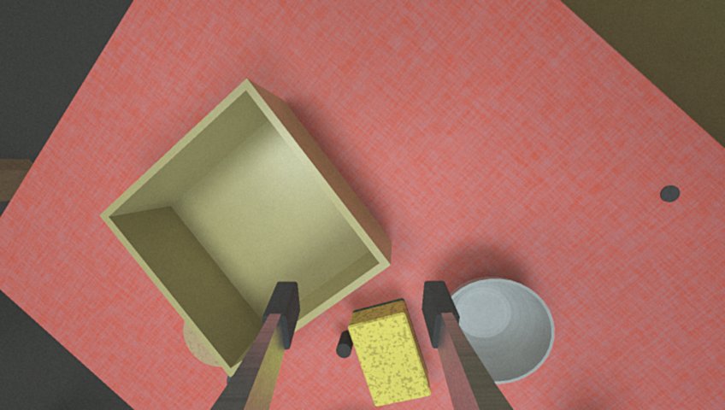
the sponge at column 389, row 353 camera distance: 333 millimeters
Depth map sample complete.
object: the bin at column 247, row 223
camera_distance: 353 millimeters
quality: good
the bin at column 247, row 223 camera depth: 353 millimeters
